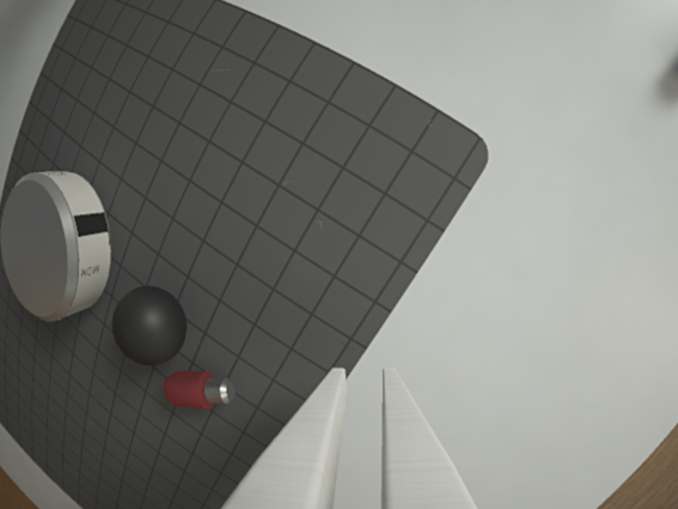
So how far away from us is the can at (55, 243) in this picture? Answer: 6.5 in
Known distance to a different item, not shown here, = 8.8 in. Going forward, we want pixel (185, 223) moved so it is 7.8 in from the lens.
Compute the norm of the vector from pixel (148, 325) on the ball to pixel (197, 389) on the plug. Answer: 1.7 in
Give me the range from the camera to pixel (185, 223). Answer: 7.3 in
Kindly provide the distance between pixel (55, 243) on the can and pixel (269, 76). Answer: 5.5 in
